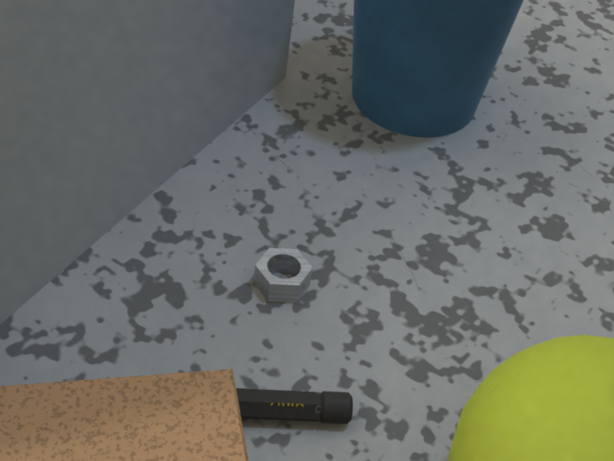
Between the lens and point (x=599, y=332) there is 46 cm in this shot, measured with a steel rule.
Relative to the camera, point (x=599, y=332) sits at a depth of 46 cm.
